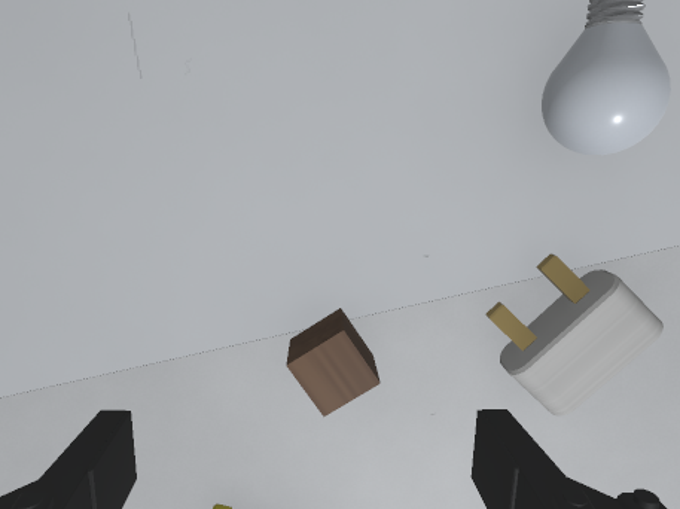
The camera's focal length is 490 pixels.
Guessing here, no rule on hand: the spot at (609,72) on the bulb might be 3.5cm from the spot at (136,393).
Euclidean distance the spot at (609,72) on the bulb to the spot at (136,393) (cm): 17.6
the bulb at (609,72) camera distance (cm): 12.8
